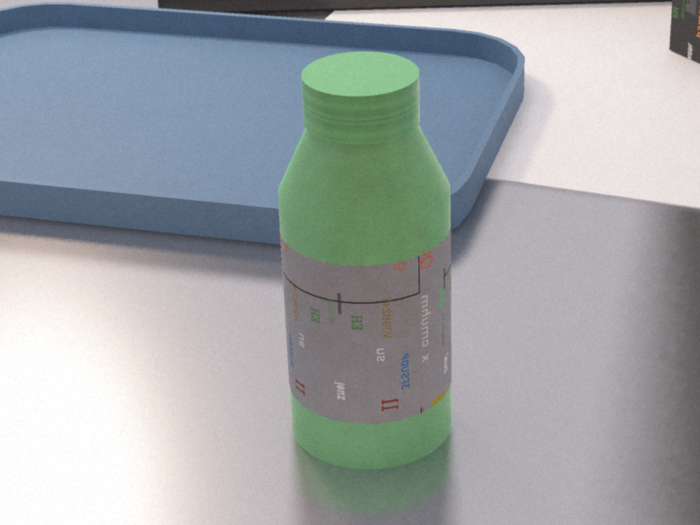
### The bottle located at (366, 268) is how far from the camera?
around 16.3 in

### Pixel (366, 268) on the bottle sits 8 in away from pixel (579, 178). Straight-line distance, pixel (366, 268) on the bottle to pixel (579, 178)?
8 in

